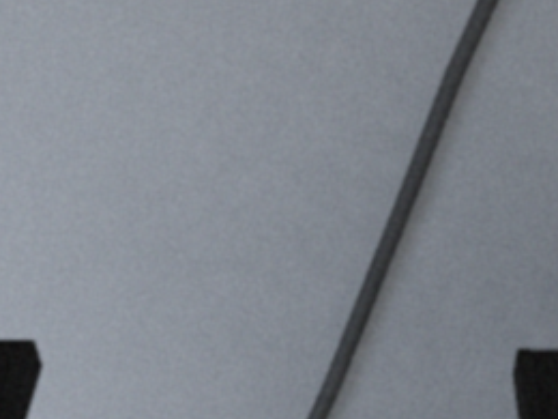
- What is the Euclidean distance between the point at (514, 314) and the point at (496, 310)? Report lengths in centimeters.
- Approx. 0.4 centimeters
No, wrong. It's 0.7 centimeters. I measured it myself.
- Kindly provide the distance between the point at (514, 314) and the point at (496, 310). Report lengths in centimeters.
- 0.7 centimeters
